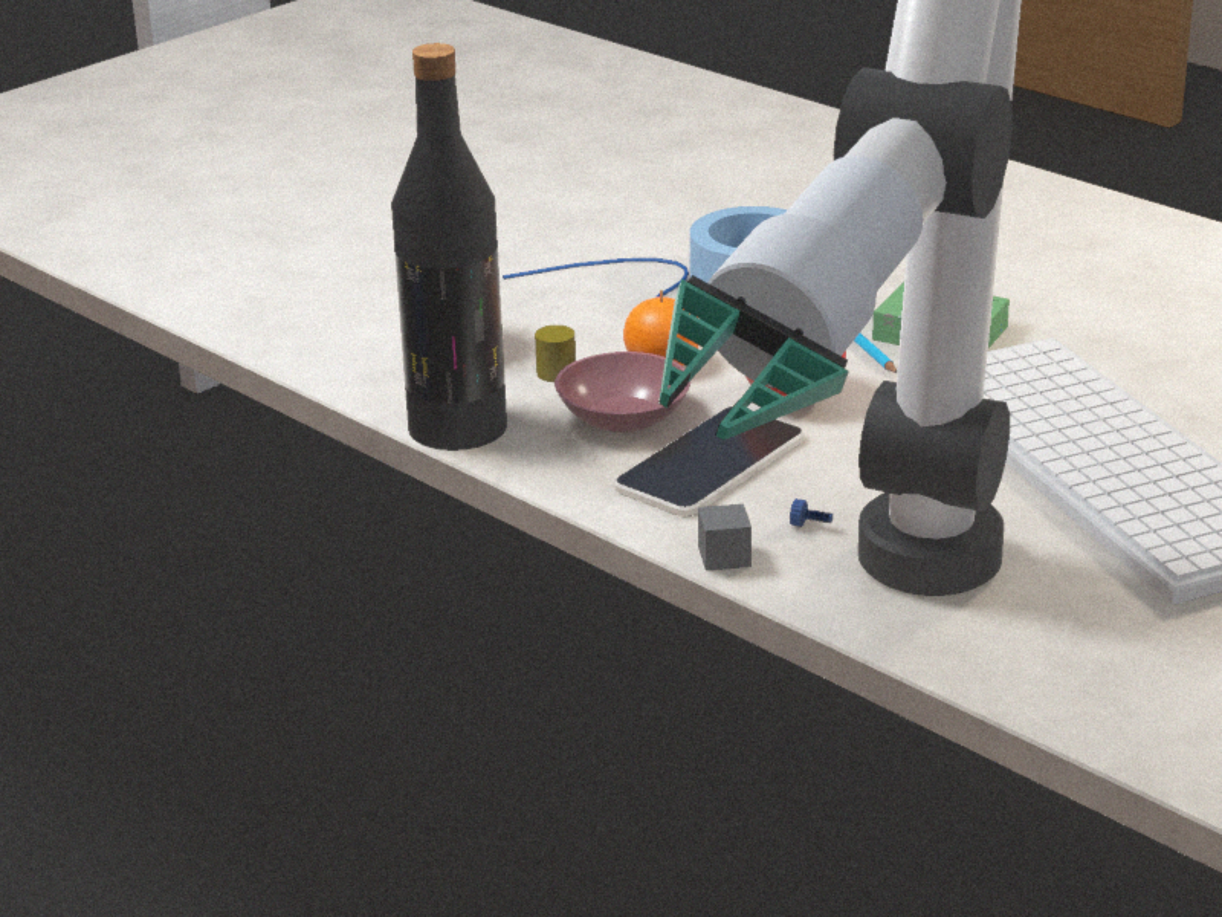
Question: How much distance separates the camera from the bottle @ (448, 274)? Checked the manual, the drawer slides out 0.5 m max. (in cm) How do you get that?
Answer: Physical size ~ 7.4 cm
Edges: (395, 249), (497, 243)
Size in the image = sqrt((497 - 395)**2 + (249 - 243)**2) = 102 px
Focal length ~ 2370 px
Distance = focal length * physical size / size in the image = 2370 * 7.4 / 102 = 171.9 cm
